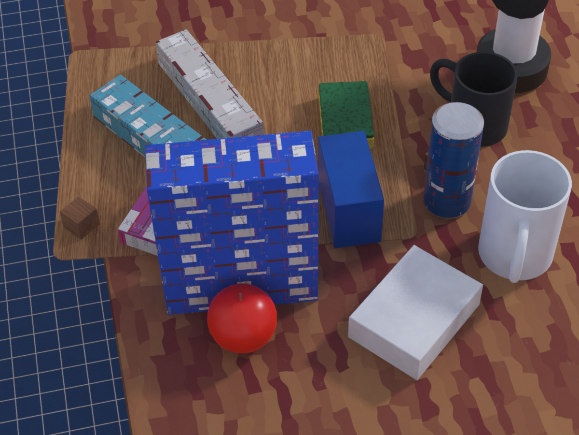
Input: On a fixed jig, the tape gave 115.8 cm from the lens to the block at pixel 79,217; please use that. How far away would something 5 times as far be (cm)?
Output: 579
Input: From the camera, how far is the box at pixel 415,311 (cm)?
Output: 107.2
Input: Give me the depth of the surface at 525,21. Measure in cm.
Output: 123.5
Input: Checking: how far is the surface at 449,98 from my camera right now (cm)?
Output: 126.5
